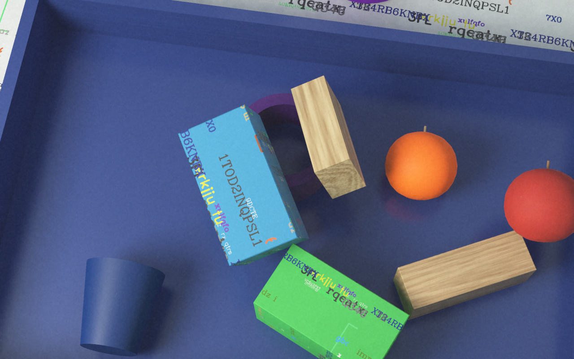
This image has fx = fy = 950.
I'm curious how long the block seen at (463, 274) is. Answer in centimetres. 12.9
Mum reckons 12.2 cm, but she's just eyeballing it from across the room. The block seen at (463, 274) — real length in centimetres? 12.9
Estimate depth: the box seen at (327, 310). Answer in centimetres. 85.5
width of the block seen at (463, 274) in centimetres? 5.2
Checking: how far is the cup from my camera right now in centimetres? 86.3
